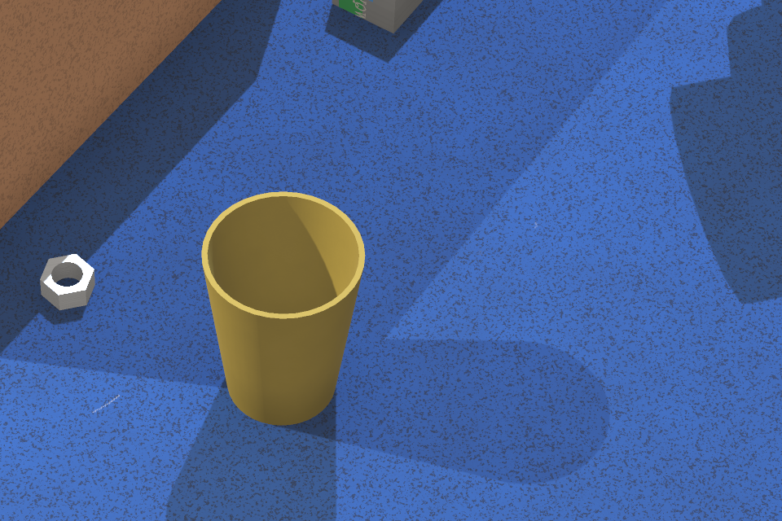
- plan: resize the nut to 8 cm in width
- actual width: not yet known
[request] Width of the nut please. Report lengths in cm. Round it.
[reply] Approx. 3 cm
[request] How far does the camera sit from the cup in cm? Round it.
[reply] Approx. 165 cm
